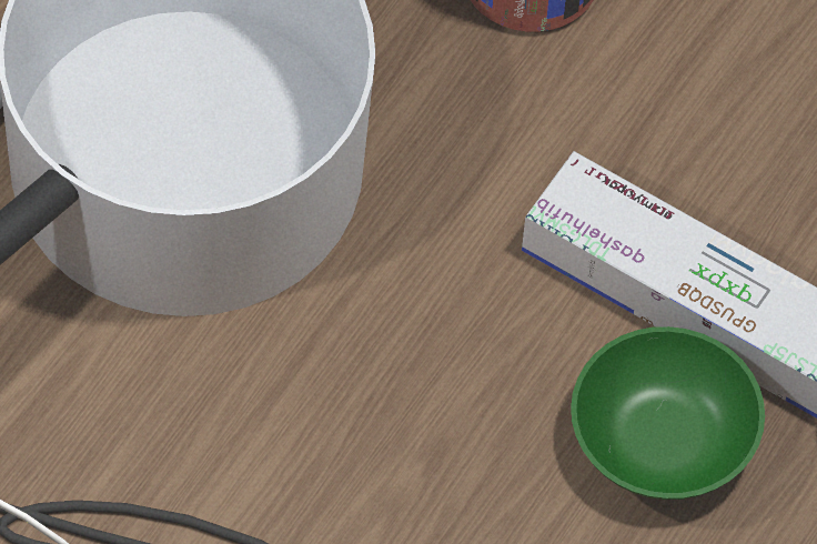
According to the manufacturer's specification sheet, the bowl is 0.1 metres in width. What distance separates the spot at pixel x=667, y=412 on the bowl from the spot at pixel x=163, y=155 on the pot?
0.31 metres
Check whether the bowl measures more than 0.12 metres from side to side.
No.
